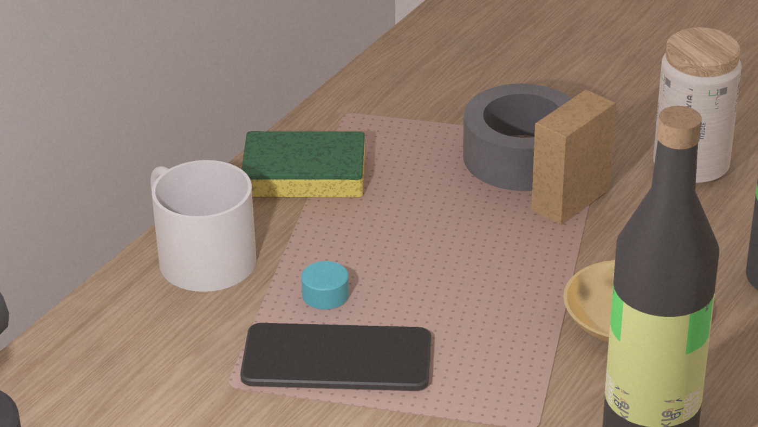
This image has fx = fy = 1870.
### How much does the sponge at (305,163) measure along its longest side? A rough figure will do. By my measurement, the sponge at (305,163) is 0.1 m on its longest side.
0.1 m, as you mentioned.

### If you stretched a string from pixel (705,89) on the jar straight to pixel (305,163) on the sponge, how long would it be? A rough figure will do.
Straight line: 0.3 m.

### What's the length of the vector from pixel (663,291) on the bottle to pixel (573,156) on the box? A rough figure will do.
0.3 m

